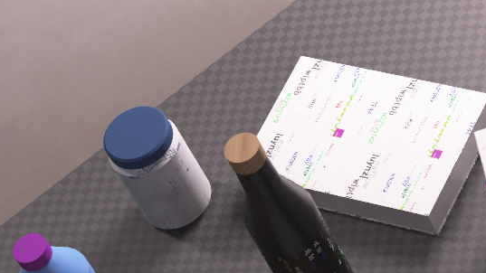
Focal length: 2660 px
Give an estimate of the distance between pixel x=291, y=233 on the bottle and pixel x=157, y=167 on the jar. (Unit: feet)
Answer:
Looks like 0.7 feet.
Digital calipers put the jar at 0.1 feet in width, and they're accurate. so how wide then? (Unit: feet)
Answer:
0.1 feet
